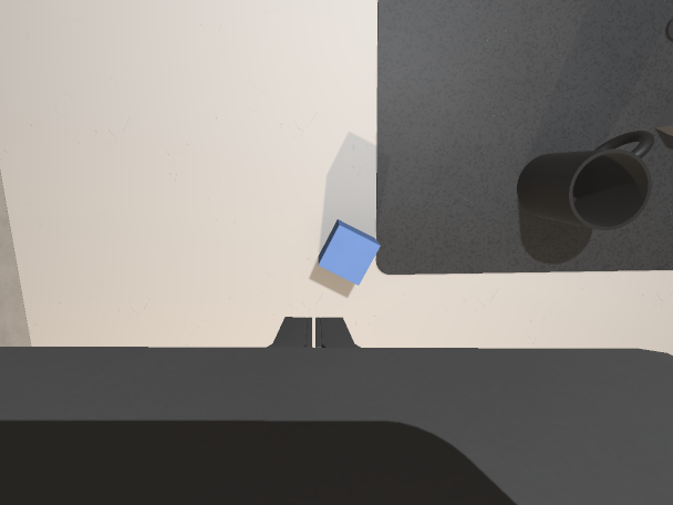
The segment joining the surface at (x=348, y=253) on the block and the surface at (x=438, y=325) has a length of 149 millimetres.
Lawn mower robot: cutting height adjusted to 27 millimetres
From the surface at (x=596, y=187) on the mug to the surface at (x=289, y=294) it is 331 millimetres.
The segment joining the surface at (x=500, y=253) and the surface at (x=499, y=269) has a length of 19 millimetres.
